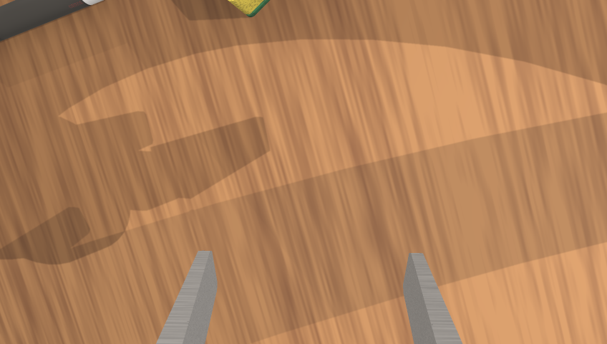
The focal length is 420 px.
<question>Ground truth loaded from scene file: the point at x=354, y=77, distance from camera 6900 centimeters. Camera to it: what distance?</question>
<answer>That 6900 centimeters doesn't fit this picture. I'd estimate 23.6 centimeters.</answer>
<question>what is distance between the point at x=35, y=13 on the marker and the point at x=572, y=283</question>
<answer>33.9 centimeters</answer>
